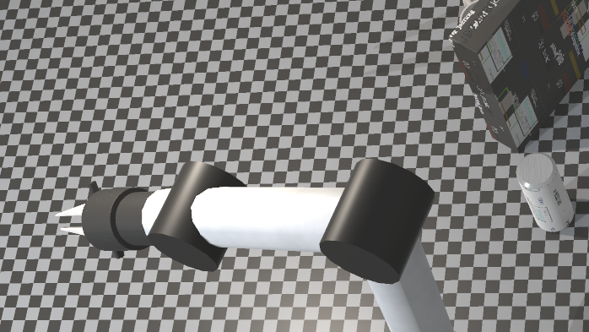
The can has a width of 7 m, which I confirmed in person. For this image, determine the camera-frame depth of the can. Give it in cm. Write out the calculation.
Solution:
7 m can't be right, so I'll go by the picture.
Actual span ≈ 5.1 cm
Edge pixels: (526, 199), (563, 184)
Span in pixels = √((563 - 526)² + (199 - 184)²) = 40 px
Focal length ≈ 1880 px
Depth = focal length × actual span / span in pixels = 1880 × 5.1 / 40 = 239.7 cm
